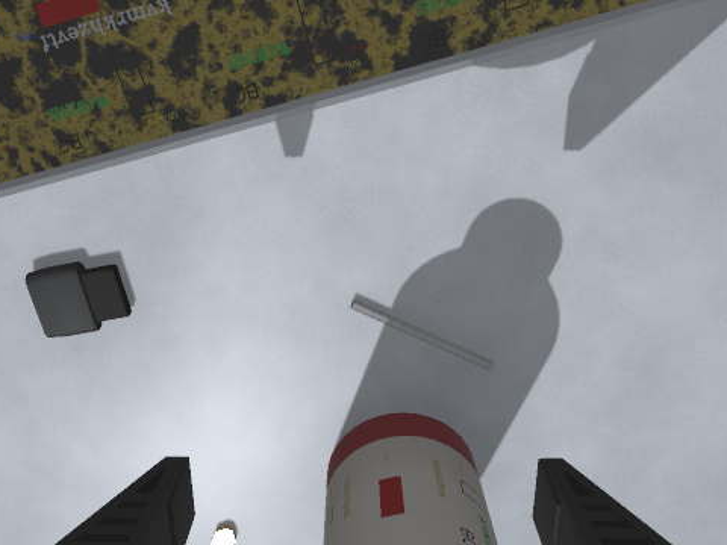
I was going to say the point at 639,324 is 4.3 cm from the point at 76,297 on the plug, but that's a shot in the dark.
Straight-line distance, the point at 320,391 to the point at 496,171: 9.8 cm.
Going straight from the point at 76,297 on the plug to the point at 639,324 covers 19.1 cm.
